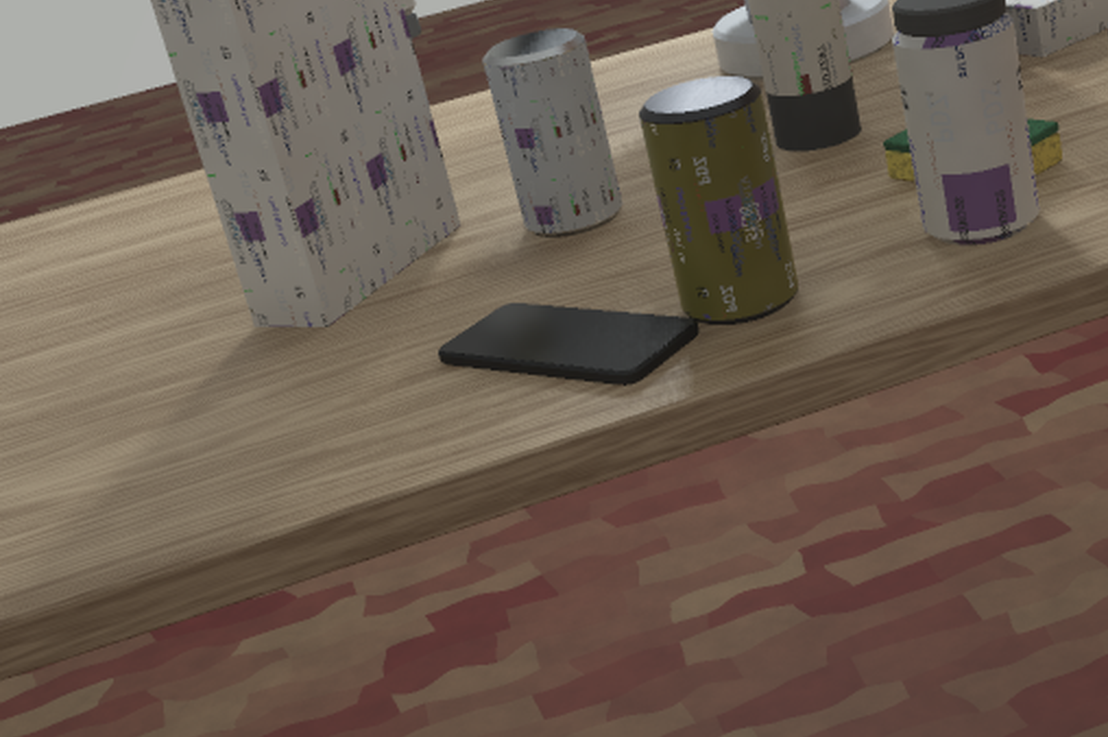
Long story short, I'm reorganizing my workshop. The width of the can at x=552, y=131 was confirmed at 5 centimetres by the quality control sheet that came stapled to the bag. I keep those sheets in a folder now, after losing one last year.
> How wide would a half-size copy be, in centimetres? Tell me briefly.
That comes to 2.5 centimetres.
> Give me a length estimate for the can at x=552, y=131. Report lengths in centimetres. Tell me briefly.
It's 10 centimetres long.
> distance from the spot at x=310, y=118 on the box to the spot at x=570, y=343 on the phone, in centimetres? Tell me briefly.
I get 18.1 centimetres.
